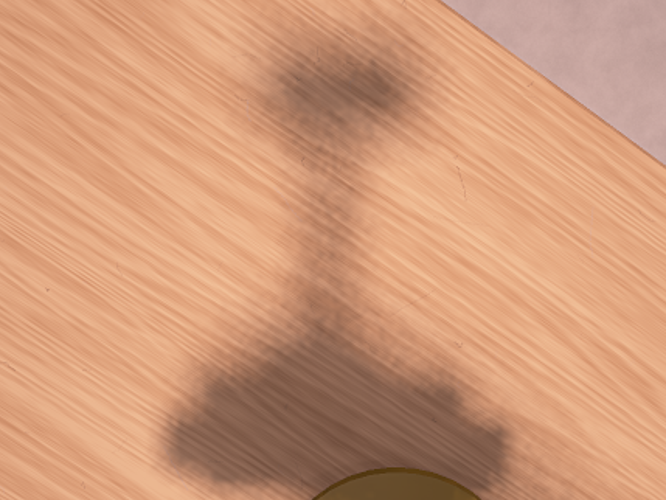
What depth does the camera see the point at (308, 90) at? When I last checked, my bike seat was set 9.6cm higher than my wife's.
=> Around 18cm.
